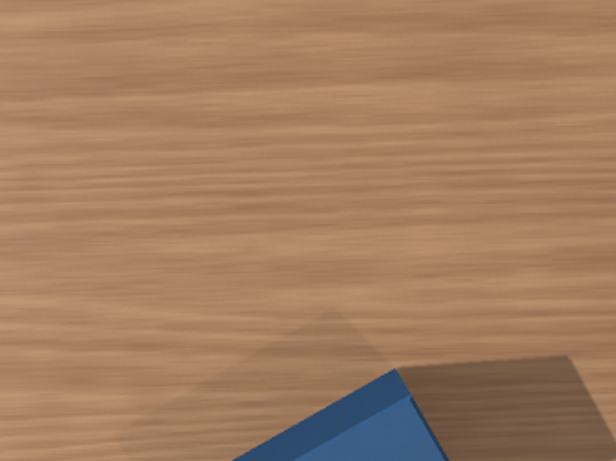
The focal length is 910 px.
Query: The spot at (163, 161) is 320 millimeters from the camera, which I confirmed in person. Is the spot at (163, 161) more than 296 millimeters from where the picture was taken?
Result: yes
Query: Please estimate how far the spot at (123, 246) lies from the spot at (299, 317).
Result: A straight line from the spot at (123, 246) to the spot at (299, 317) would be 69 millimeters long.
